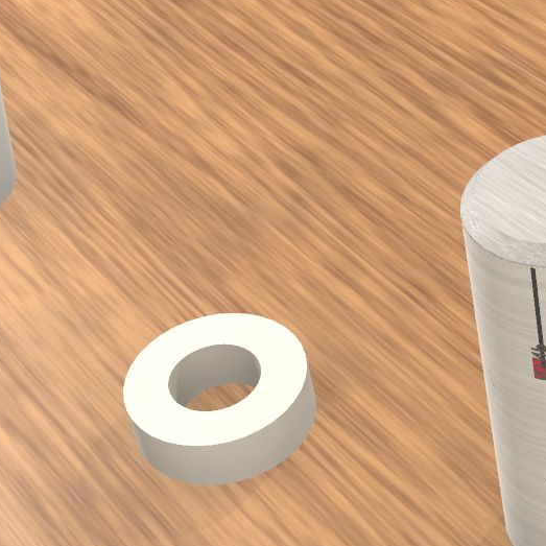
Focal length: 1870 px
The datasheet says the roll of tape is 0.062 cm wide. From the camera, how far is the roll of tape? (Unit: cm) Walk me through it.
0.062 cm can't be right, so I'll go by the picture.
True size ~ 6.2 cm
Edges: (131, 426), (309, 371)
Size in pixels = sqrt((309 - 131)**2 + (426 - 371)**2) = 186 px
Depth = focal length * true size / size in pixels = 1870 * 6.2 / 186 = 62.3 cm
